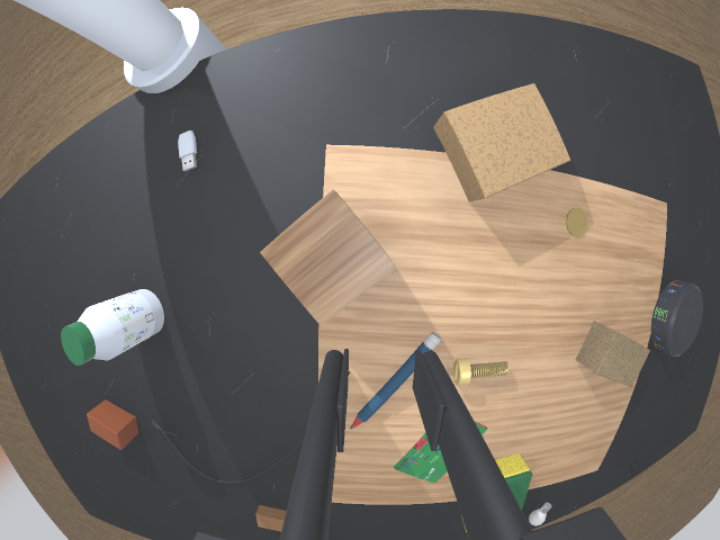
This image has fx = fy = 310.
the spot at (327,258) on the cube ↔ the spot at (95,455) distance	49.8 cm
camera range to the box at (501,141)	17.8 cm
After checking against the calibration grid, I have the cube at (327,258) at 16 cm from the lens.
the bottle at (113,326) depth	16.1 cm
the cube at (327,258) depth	16 cm
